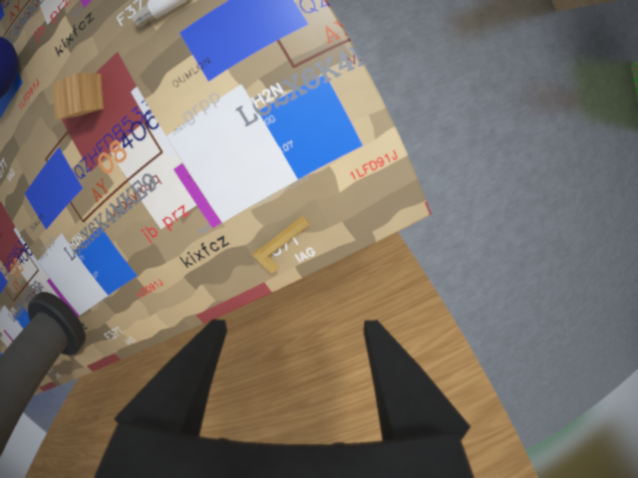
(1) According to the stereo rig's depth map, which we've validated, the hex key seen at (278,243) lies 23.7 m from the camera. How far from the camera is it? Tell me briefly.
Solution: Roughly 23.7 centimeters. The 23.7 m figure must have the wrong number or unit.
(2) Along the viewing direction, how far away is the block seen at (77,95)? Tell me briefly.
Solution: It's roughly 15.6 centimeters from the lens.
